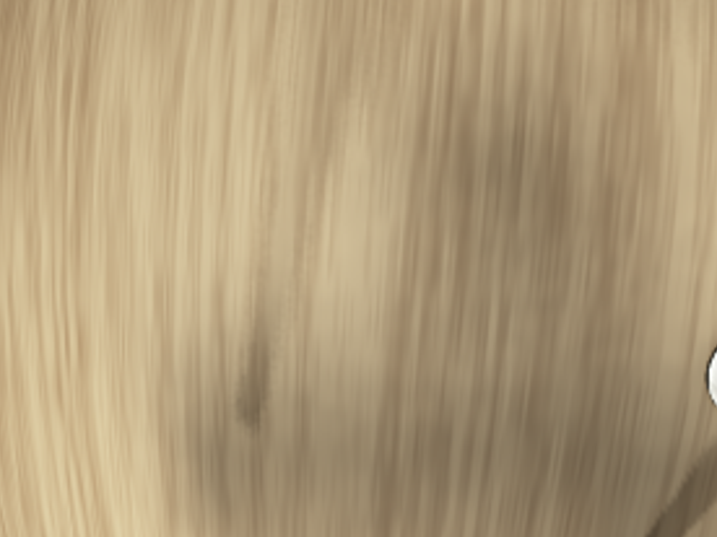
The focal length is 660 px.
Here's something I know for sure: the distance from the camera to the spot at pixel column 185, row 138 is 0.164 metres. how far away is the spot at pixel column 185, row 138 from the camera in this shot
0.164 metres
